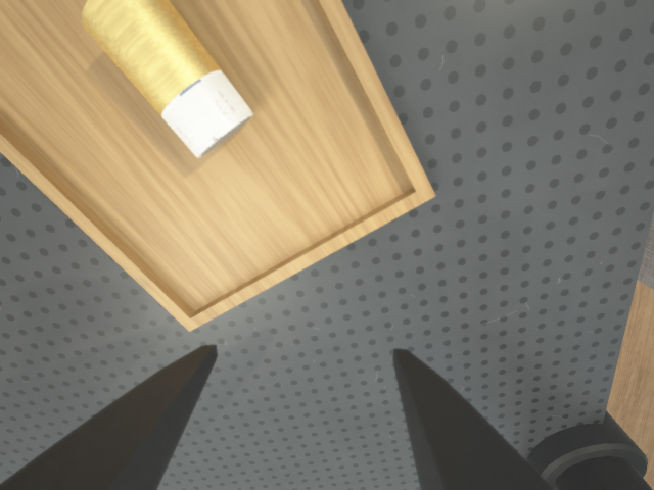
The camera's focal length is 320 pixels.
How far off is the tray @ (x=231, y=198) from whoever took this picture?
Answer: 177 millimeters
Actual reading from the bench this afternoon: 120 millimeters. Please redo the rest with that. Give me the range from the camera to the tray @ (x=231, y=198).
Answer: 120 millimeters
